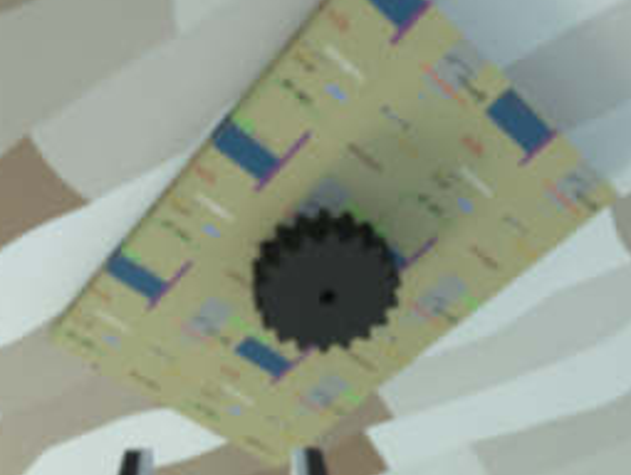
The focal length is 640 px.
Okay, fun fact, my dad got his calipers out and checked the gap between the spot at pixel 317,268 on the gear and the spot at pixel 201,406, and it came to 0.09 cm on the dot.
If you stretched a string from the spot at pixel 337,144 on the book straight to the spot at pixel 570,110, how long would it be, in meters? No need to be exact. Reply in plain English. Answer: They're about 0.08 m apart.
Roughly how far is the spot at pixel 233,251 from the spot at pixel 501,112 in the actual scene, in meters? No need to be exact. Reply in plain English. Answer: Estimated: 0.09 m.
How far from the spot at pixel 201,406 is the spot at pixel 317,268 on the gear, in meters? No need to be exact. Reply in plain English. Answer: 0.09 cm can't be right. It looks like about 0.09 m.
